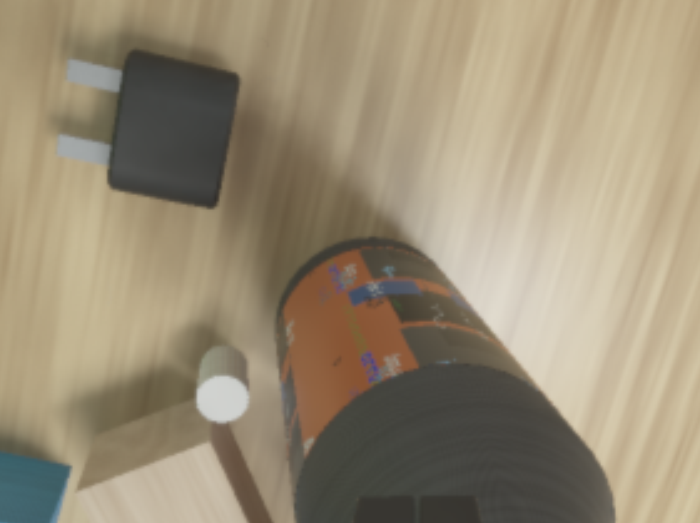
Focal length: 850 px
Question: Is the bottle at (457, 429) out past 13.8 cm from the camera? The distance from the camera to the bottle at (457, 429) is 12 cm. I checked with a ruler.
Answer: No

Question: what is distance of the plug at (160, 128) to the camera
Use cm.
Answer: 19.6 cm

